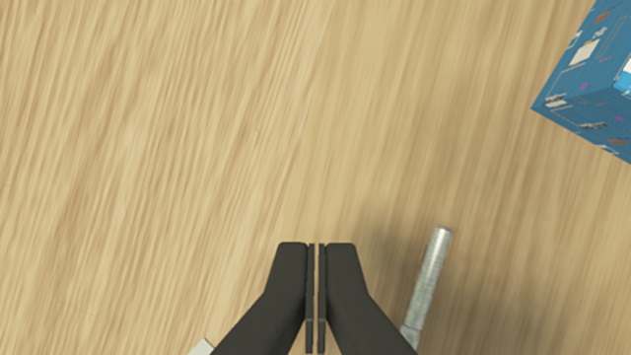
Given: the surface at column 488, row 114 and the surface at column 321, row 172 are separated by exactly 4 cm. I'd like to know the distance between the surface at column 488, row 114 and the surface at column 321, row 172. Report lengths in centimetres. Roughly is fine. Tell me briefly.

From what you told me, 4 cm.

